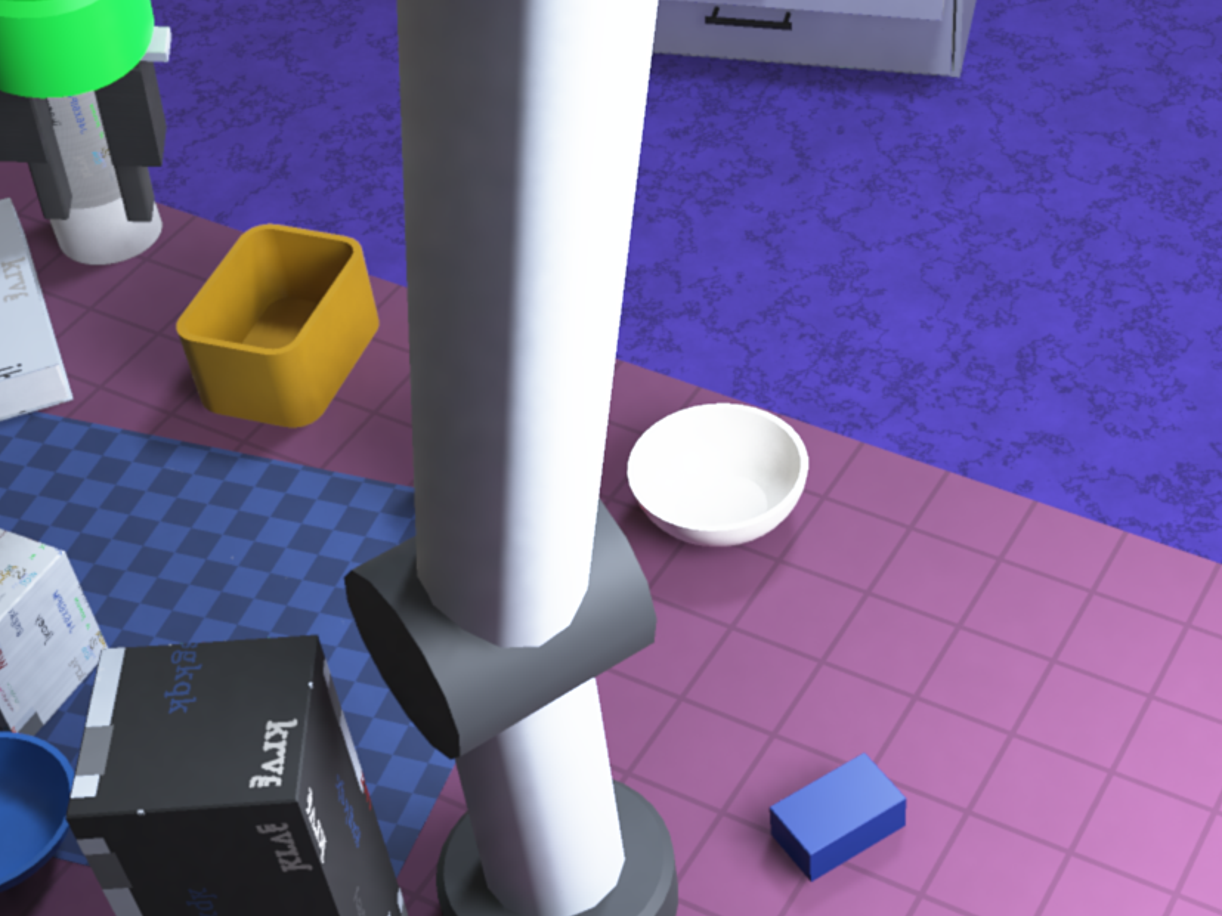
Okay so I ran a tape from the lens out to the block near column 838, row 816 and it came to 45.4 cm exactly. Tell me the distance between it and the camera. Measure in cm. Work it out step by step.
Distance = 45.4 cm (given)
No estimate is needed, so the answer is 45.4 cm.
